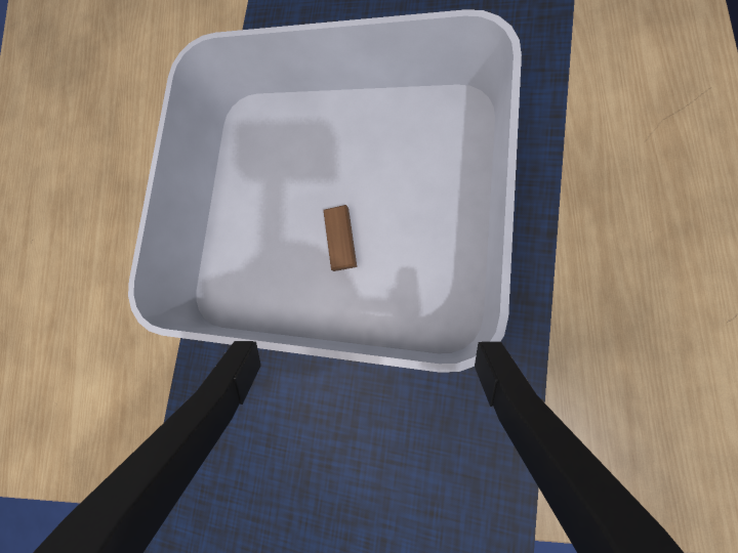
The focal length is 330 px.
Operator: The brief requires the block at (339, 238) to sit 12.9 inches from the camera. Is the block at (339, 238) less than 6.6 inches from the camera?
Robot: No.
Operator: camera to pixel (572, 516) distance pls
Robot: Pixel (572, 516) has a depth from the camera of 3.1 inches.
